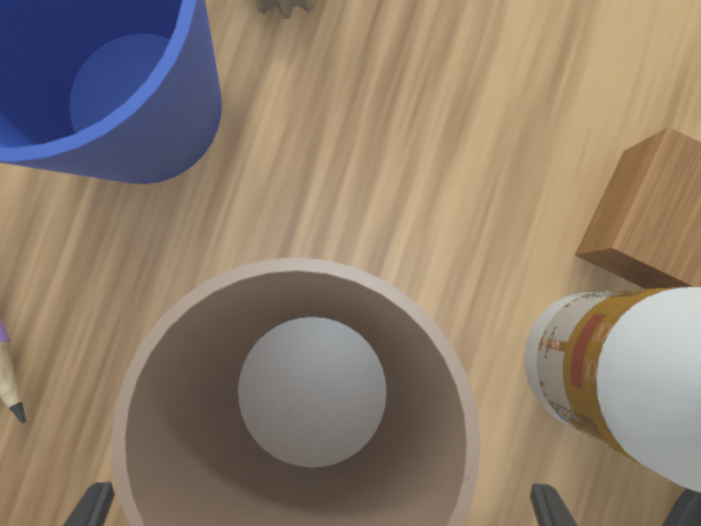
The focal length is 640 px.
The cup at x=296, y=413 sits 22.3 cm from the camera.
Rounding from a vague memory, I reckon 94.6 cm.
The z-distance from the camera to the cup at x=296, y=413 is 22.3 cm.
